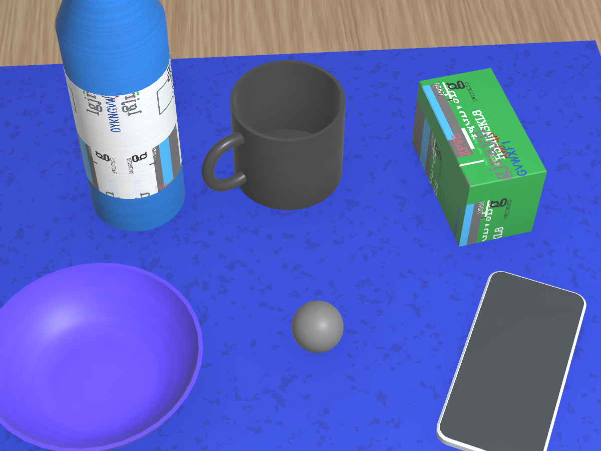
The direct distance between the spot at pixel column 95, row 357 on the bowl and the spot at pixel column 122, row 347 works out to 2 centimeters.
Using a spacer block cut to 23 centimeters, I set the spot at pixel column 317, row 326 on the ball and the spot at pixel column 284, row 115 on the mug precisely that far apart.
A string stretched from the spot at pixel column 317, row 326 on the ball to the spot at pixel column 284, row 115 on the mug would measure 23 centimeters.
